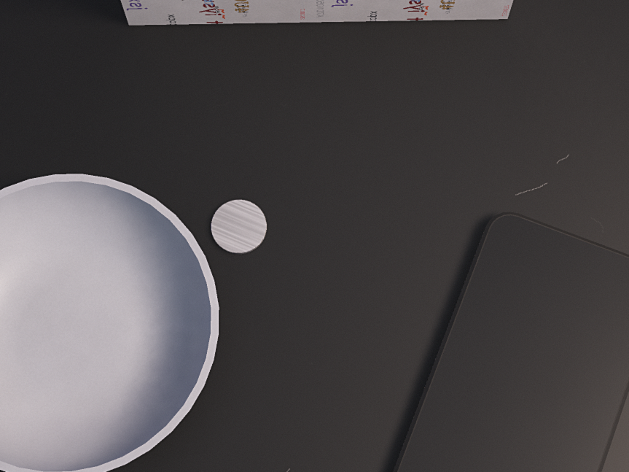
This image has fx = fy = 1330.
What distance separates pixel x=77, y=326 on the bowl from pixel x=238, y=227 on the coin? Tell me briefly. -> Going straight from pixel x=77, y=326 on the bowl to pixel x=238, y=227 on the coin covers 0.076 m.
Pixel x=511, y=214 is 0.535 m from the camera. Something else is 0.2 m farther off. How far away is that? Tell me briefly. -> That would be 0.735 m.
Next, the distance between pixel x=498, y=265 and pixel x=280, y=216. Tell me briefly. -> Straight-line distance, pixel x=498, y=265 to pixel x=280, y=216: 0.09 m.
